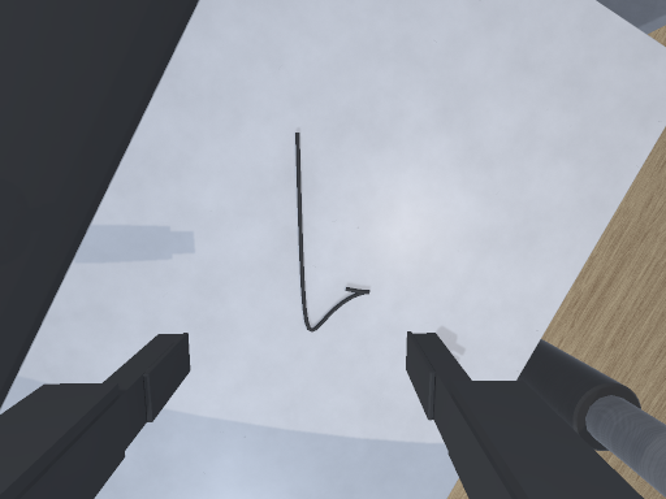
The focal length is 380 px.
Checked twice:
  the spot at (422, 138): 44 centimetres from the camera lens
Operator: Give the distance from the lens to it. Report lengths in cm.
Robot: 44
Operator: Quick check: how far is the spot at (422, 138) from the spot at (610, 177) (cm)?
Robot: 23.7
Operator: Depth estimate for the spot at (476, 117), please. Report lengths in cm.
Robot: 44.2
